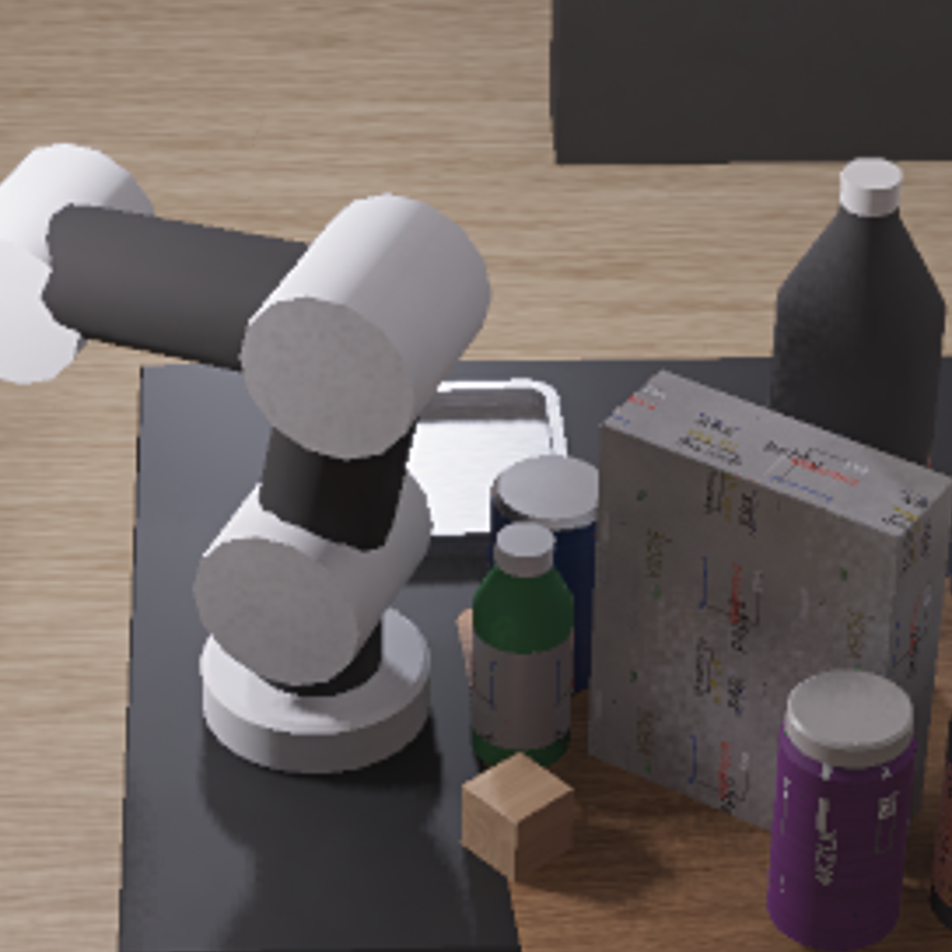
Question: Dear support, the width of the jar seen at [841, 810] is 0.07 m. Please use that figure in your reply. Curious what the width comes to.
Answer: 0.07 m

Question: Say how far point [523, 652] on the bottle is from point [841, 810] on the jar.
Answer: 0.23 m

